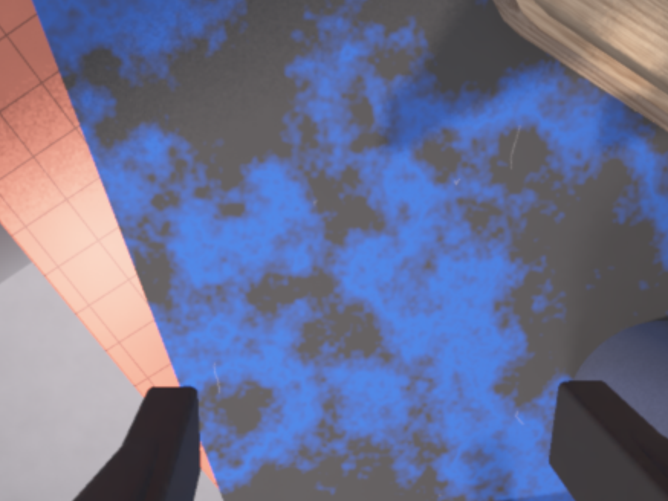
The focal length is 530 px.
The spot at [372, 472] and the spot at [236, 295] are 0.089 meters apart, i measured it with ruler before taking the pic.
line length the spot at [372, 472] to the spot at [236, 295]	0.089 meters
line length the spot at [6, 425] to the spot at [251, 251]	0.85 meters
